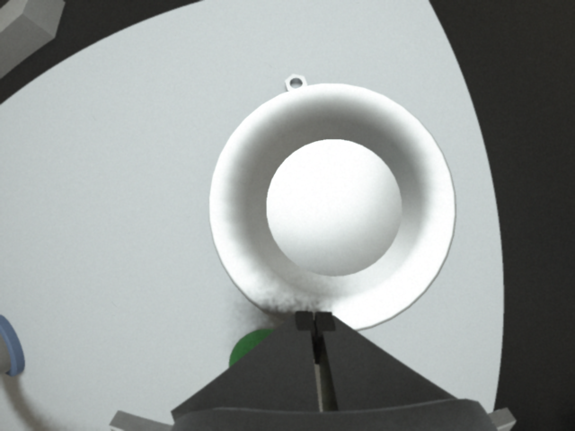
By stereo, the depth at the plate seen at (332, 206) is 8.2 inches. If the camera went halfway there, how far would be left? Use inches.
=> 4.1 inches
